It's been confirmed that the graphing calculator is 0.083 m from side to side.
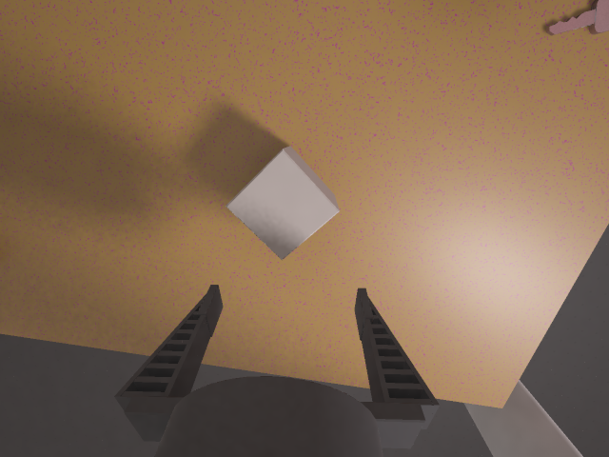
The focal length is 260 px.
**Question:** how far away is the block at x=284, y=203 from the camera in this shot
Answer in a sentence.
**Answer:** In camera coordinates, the block at x=284, y=203 has a depth of 0.146 m.

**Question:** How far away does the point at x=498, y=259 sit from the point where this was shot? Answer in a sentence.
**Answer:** The point at x=498, y=259 has a depth from the camera of 0.201 m.

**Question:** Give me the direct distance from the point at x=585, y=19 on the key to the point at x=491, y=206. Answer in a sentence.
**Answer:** A straight line from the point at x=585, y=19 on the key to the point at x=491, y=206 would be 0.112 m long.

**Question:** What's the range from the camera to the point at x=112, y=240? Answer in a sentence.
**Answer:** Relative to the camera, the point at x=112, y=240 sits at a depth of 0.21 m.

